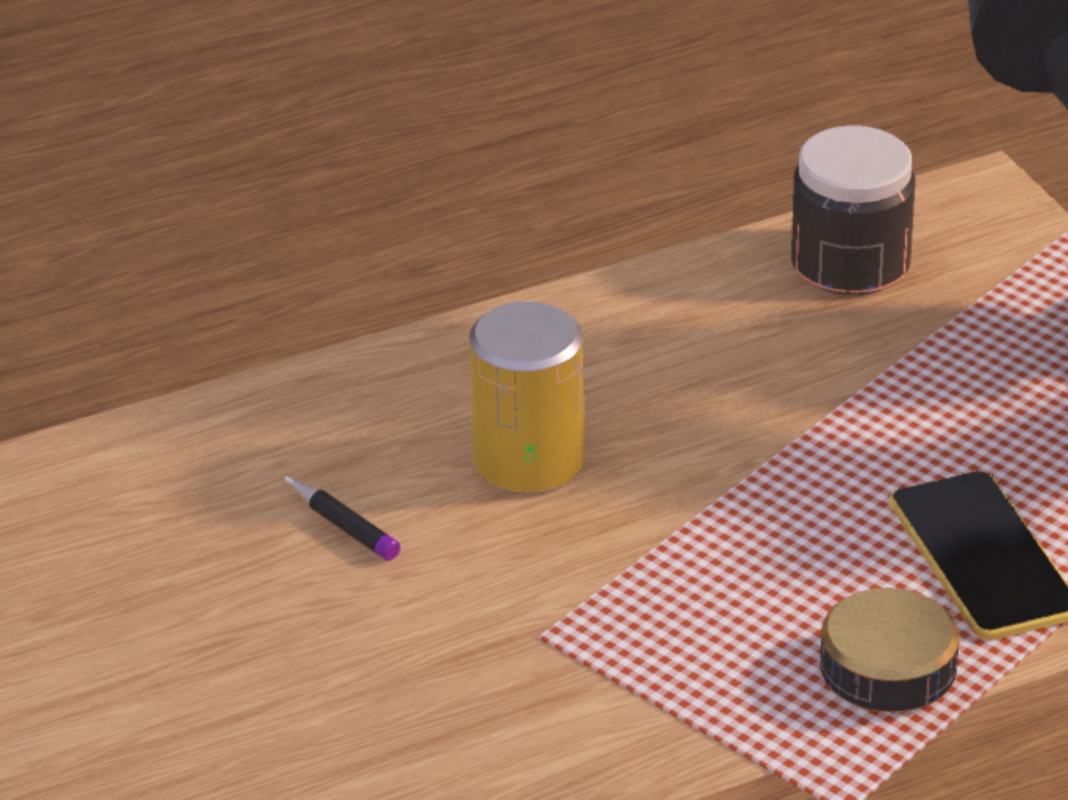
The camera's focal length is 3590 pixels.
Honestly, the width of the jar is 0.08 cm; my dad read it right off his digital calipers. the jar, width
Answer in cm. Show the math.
0.08 cm can't be right, so I'll go by the picture.
Depth ≈ 252.5 cm
Opposite edges: (794, 208), (913, 212)
Apparent span = sqrt((913 - 794)^2 + (212 - 208)^2) = 119 px
Physical span = depth * apparent span / focal length = 252.5 * 119 / 3590 = 8.4 cm
